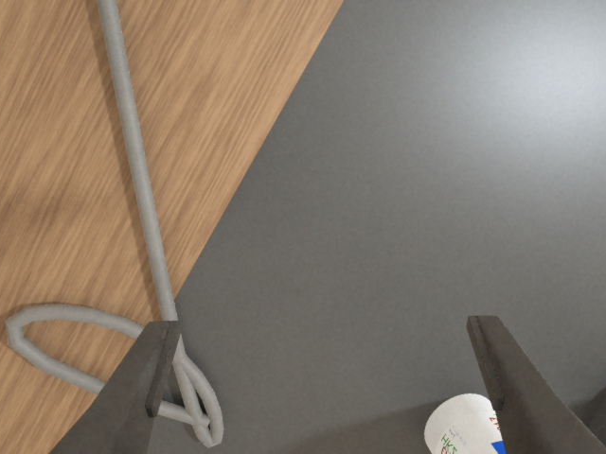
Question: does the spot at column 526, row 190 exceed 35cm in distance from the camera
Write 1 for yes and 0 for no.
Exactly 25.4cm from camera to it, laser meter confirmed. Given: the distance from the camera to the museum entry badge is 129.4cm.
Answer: 0.

